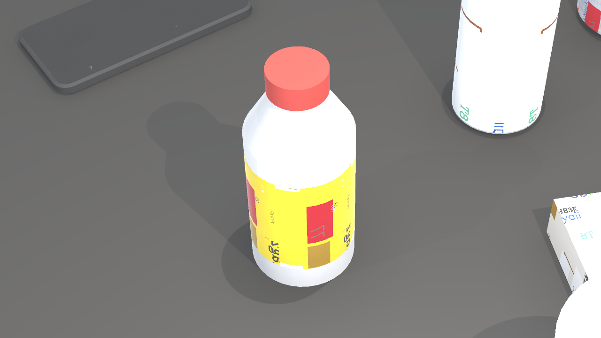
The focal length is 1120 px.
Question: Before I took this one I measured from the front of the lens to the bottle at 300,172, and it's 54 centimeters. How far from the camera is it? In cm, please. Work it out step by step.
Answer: Distance from the camera ≈ 54.0 cm, as given
There's nothing to calculate: the depth is 54.0 cm.
